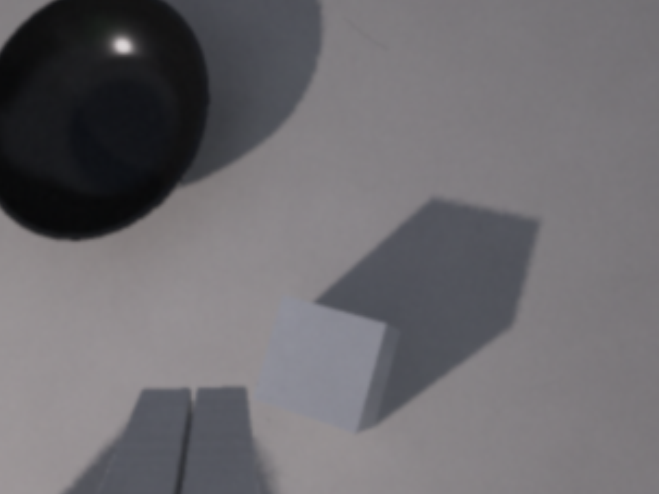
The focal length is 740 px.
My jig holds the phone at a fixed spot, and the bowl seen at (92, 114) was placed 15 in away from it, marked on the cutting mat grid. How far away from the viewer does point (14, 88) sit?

Around 14.6 in.

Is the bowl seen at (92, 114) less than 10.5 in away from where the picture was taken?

Nope.

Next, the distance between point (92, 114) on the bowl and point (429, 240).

Around 7.4 in.

